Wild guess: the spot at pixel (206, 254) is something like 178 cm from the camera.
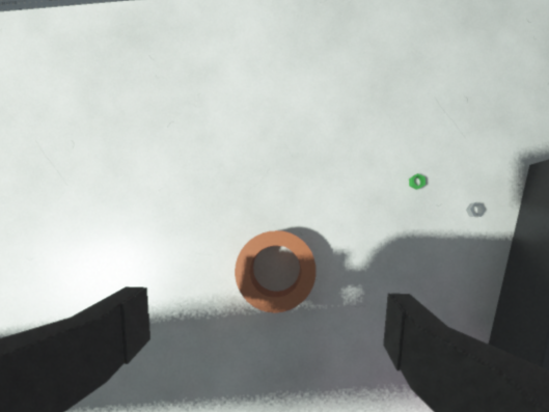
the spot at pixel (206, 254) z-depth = 18.5 cm
